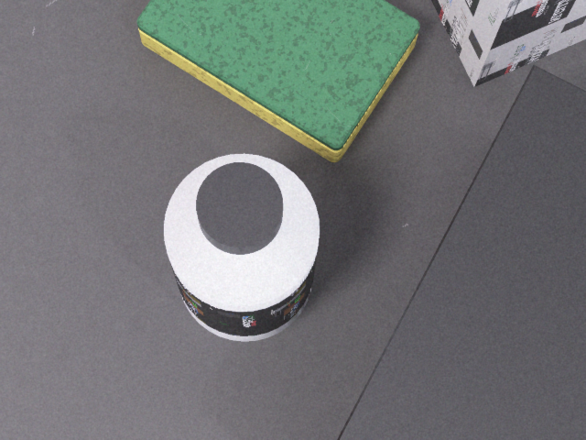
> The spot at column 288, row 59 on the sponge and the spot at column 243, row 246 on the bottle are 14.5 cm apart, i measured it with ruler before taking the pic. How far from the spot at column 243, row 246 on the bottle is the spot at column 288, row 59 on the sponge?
14.5 cm
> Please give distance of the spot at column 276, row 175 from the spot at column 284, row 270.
approx. 3.5 cm
